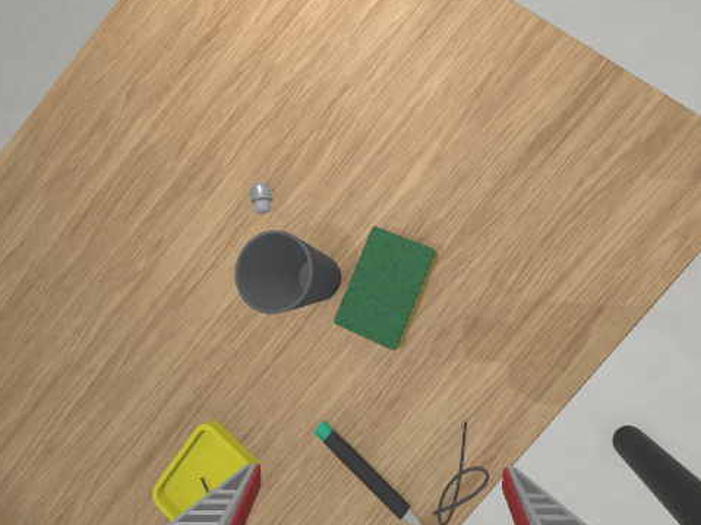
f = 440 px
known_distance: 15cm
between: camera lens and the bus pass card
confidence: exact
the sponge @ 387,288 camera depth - 44cm
